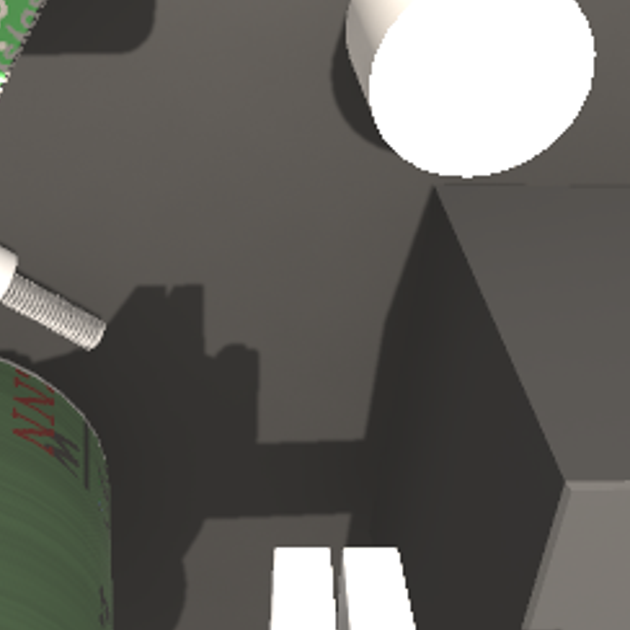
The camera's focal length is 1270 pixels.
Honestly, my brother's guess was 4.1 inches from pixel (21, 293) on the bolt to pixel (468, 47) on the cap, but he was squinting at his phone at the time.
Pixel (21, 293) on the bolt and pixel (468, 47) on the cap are 3.5 inches apart.
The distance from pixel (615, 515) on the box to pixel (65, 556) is 3.5 inches.
